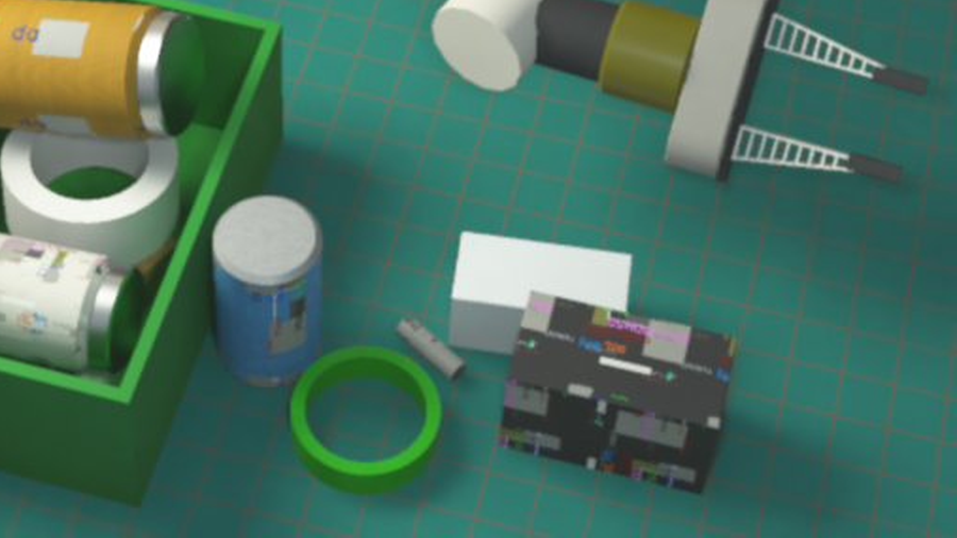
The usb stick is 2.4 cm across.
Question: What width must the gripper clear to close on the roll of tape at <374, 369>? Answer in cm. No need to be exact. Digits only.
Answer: 9

